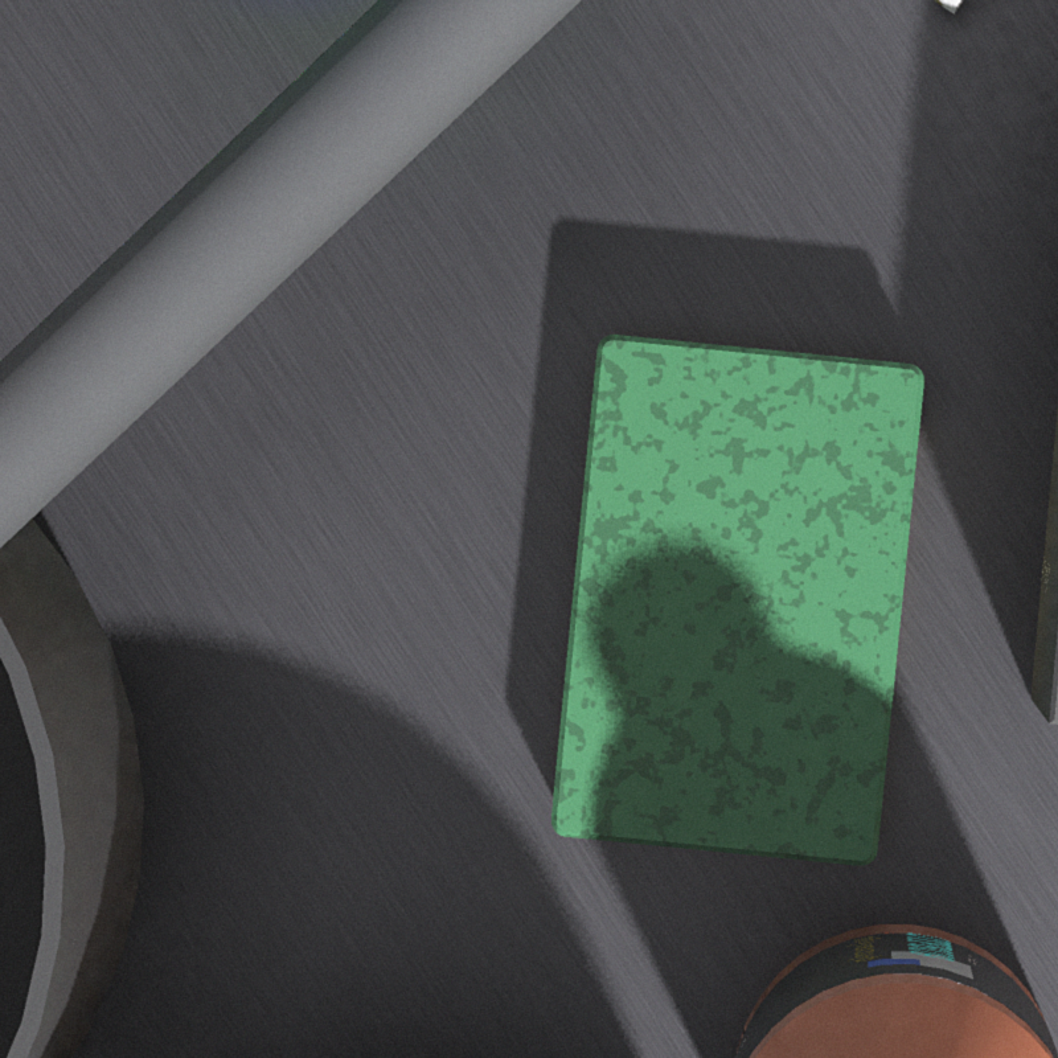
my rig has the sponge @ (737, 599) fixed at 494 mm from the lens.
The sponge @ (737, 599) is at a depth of 494 mm.
